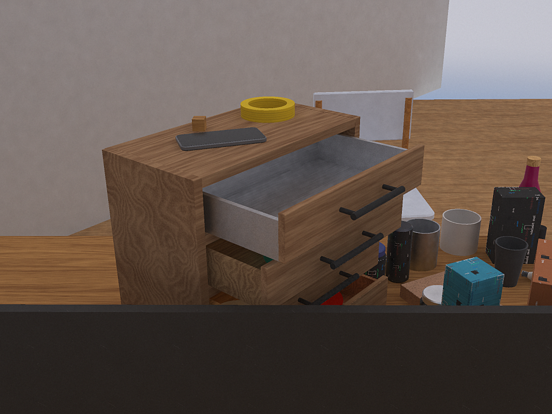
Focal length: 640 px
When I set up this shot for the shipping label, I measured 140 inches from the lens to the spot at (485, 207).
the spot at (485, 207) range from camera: 140 inches.
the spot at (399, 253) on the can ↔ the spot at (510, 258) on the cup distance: 9 inches.
